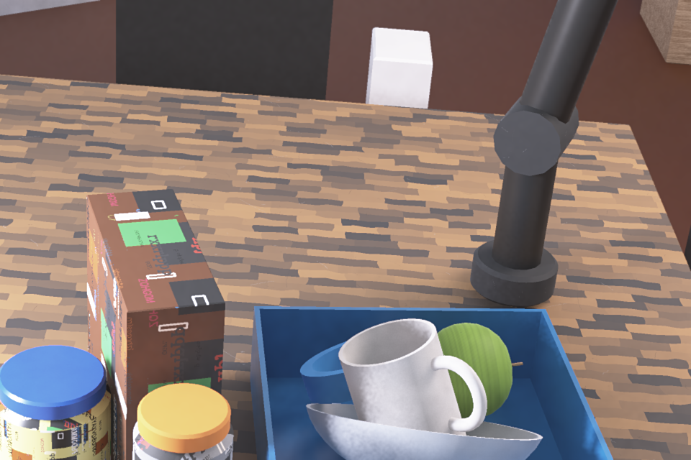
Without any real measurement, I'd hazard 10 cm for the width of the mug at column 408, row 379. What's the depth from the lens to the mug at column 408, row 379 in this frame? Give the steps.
Physical span ≈ 10.6 cm
Edge pixels: (341, 365), (481, 382)
Span in the image = √((481 − 341)² + (382 − 365)²) = 141 px
Focal length ≈ 1370 px
Distance = focal length × physical span / span in the image = 1370 × 10.6 / 141 = 103.0 cm
